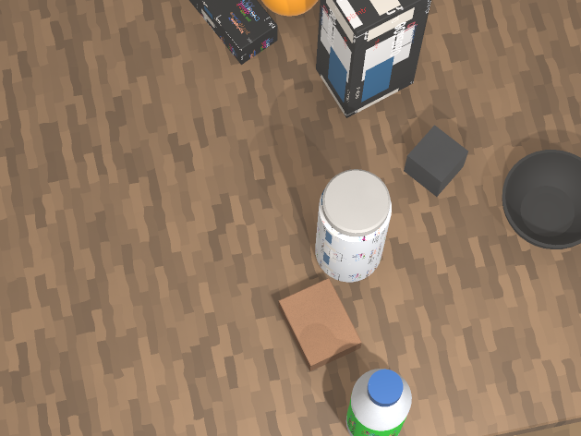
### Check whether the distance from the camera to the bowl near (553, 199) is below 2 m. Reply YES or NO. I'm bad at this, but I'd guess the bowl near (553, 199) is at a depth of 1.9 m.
YES.

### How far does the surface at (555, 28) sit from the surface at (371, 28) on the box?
roughly 0.3 m

